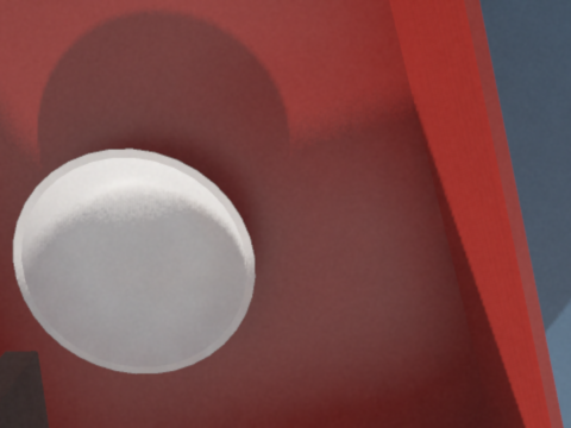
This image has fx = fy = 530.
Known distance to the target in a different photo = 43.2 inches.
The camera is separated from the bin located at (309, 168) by 8 inches.
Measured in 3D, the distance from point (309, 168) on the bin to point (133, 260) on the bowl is 3.1 inches.
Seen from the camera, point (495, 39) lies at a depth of 7.5 inches.
